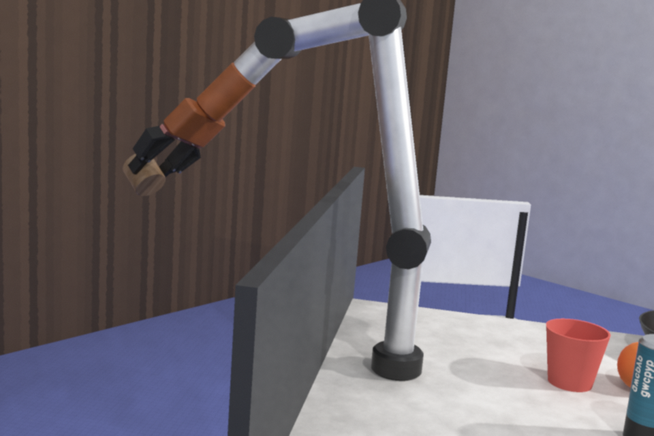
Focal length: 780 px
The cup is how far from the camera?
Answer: around 42.8 in
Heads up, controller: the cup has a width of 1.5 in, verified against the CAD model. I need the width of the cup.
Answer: 1.5 in
